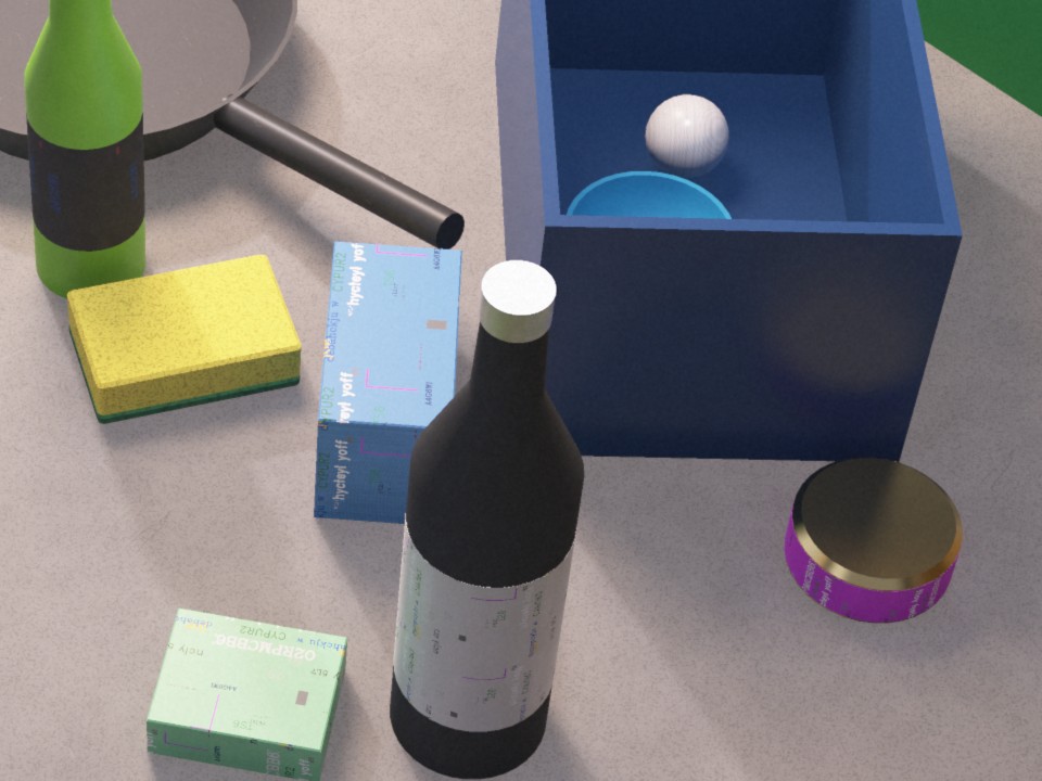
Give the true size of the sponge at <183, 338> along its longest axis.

0.4 ft

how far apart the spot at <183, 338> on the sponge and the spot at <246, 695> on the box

0.7 ft

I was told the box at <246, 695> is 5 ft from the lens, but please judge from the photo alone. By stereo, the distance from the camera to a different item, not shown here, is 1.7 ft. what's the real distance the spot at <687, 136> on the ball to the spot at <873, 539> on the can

0.9 ft

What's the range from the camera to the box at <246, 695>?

4.6 ft

